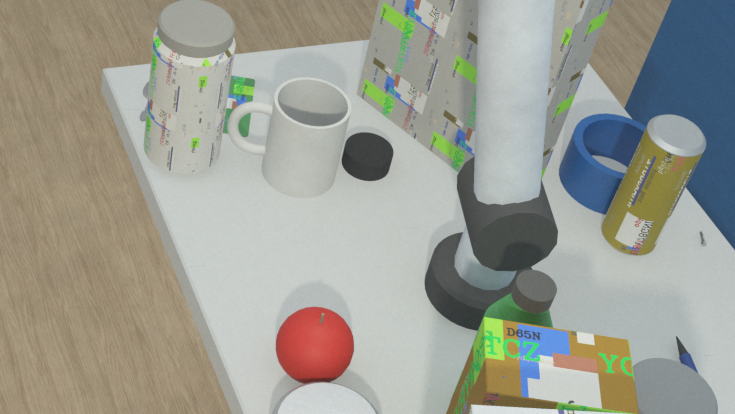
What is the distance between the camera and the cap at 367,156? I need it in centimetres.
116.4 centimeters
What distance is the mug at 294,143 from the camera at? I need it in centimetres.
109.4 centimeters
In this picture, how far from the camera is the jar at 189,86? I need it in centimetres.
105.1 centimeters
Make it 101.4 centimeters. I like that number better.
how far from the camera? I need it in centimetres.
105.1 centimeters
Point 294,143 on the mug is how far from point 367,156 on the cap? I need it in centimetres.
9.4 centimeters
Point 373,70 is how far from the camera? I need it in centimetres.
122.3 centimeters
